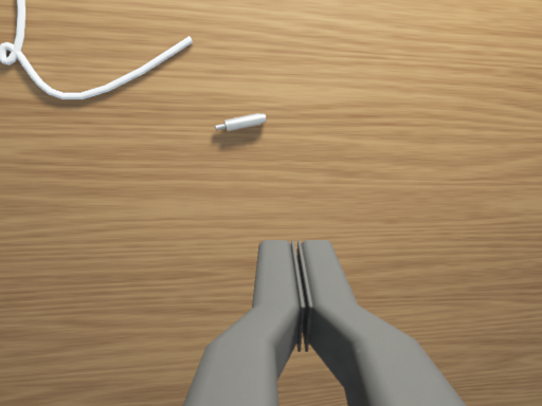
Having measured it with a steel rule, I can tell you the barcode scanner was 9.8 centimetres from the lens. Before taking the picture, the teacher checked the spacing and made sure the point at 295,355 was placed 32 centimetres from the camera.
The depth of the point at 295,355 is 32 centimetres.
